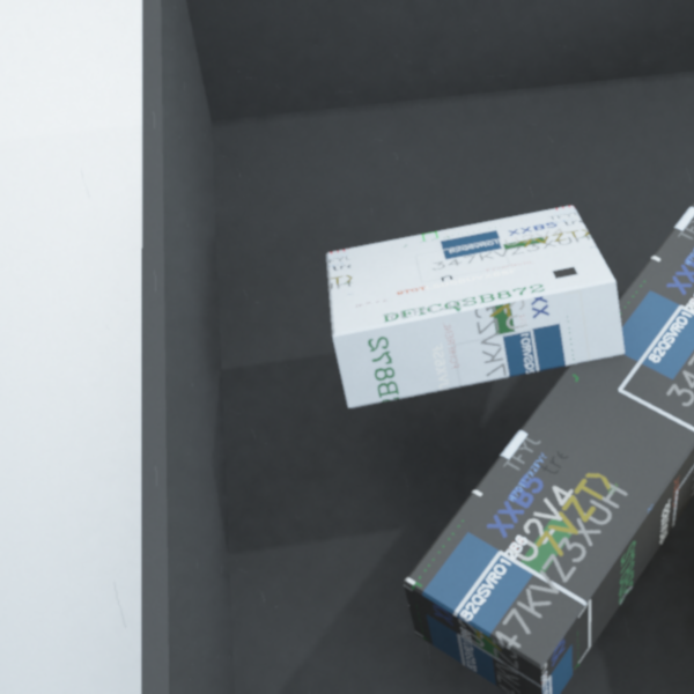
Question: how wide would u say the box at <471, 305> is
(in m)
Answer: Somewhere near 0.084 m.

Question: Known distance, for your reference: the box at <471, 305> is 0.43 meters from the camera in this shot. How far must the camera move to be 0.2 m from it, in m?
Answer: That comes to 0.23 m.

